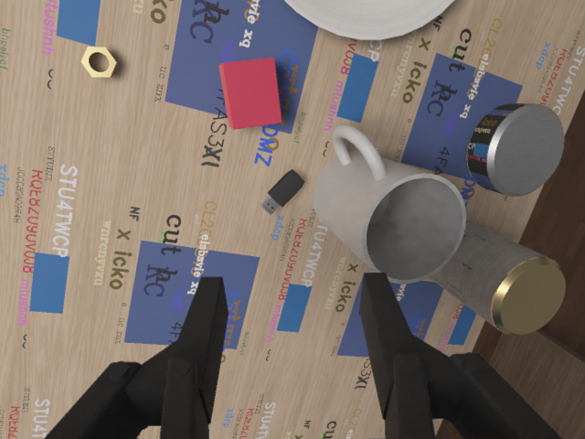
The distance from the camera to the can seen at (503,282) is 27.2 cm.
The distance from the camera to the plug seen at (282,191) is 32.2 cm.
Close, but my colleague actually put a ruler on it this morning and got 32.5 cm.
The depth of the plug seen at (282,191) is 32.5 cm.
